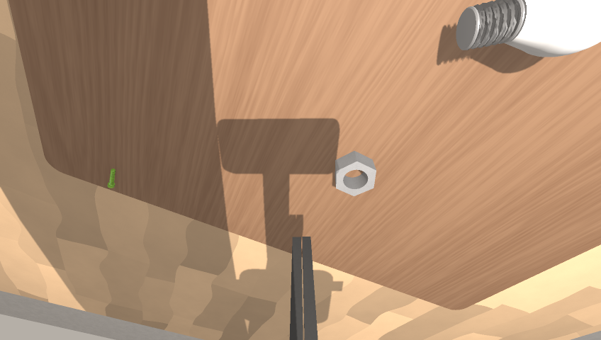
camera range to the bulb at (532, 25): 88 millimetres
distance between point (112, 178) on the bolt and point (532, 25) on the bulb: 264 millimetres
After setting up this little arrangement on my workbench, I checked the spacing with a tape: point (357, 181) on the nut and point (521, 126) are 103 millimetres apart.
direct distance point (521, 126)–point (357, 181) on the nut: 103 millimetres
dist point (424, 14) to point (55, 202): 319 millimetres
